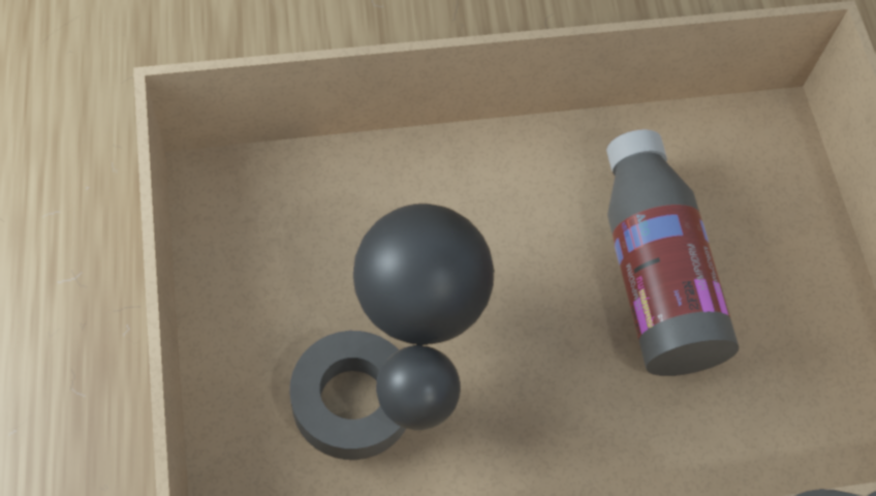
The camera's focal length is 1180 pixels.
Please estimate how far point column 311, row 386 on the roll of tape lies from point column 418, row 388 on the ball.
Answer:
approximately 6.5 centimeters
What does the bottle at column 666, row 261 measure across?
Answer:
approximately 4.5 centimeters
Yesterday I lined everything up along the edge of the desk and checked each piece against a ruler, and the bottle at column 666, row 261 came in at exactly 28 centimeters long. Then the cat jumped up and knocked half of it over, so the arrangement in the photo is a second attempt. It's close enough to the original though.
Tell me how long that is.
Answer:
28 centimeters
